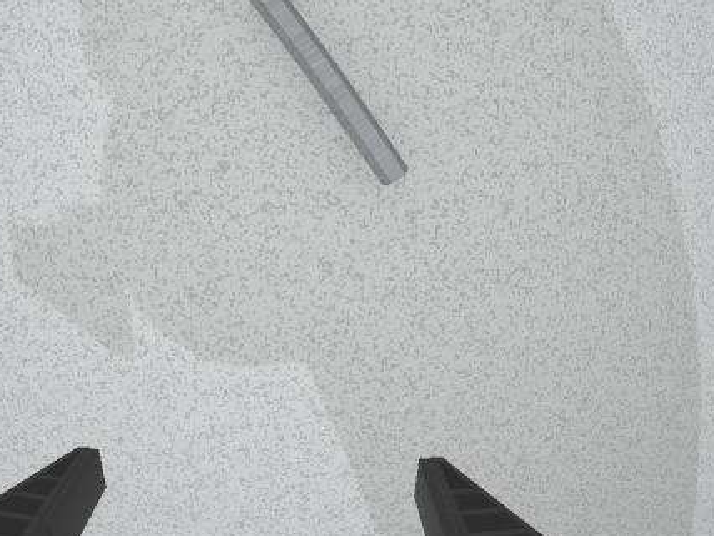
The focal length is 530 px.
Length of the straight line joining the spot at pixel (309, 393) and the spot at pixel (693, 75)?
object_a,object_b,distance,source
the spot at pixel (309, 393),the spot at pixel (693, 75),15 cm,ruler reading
15 cm
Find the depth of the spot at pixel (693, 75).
~13.5 cm
